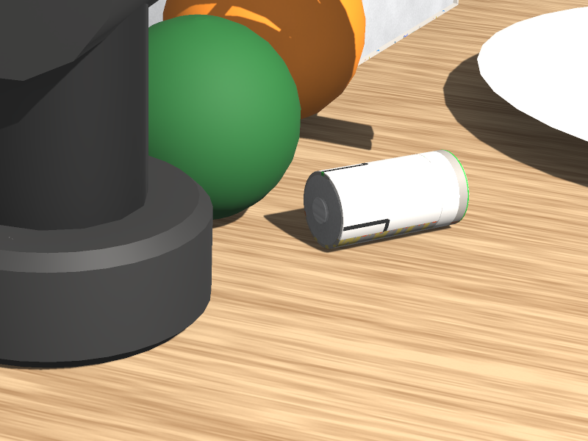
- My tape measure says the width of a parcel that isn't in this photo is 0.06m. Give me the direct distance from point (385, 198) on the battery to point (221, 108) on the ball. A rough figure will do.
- The straight-line distance between point (385, 198) on the battery and point (221, 108) on the ball is 0.06m.
